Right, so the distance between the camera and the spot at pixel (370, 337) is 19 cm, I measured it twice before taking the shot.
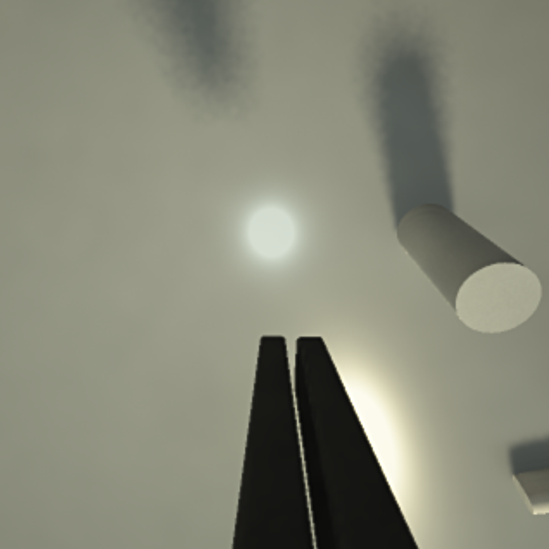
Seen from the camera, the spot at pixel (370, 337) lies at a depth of 19 cm.
